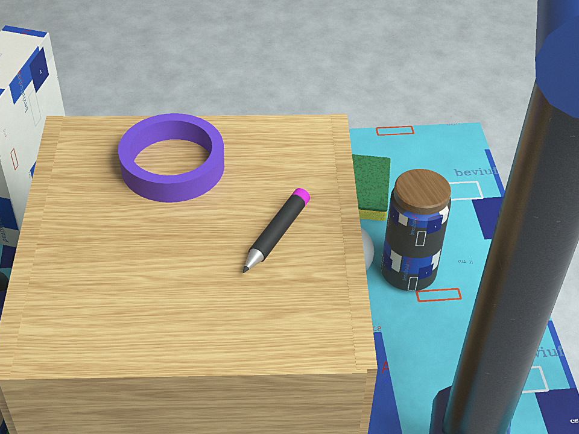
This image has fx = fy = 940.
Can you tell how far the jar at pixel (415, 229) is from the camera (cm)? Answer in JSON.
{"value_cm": 109.2}

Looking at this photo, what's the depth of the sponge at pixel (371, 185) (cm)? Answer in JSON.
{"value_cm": 127.7}

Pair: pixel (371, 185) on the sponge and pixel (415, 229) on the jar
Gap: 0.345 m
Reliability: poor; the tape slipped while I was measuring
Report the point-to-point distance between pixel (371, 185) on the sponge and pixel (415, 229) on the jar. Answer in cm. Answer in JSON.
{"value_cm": 19.6}

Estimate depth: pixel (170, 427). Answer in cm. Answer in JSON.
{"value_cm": 77.4}

